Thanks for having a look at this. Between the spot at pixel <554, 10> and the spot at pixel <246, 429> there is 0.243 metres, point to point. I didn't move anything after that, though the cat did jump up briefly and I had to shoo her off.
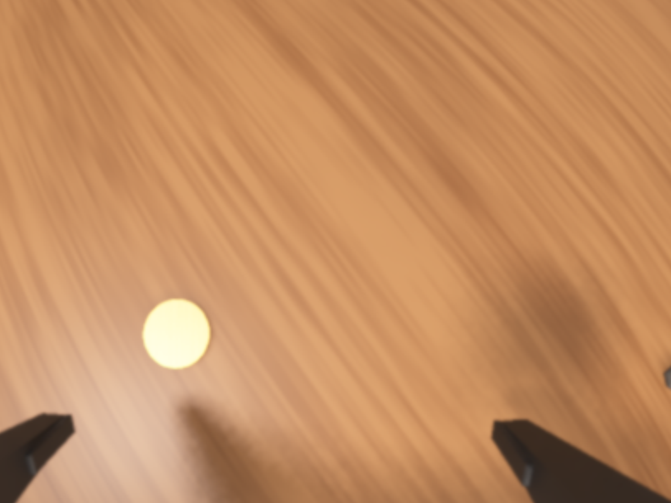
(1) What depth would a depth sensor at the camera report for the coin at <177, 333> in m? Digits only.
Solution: 0.158
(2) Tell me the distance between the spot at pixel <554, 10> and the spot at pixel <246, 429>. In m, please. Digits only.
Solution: 0.243
